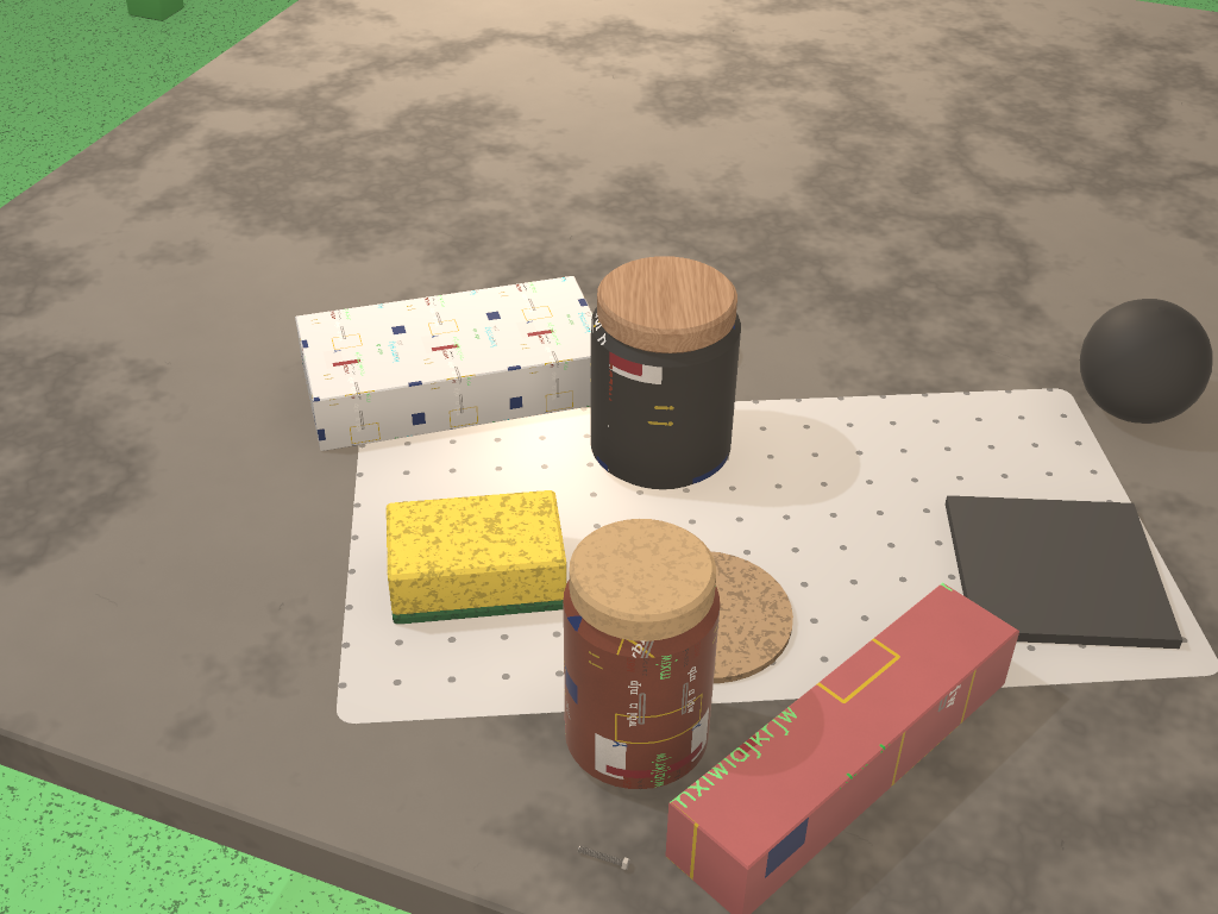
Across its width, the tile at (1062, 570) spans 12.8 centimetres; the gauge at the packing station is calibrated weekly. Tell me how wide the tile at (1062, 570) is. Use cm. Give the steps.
Physical span ≈ 12.8 cm (from the question)
So the width is 12.8 cm.
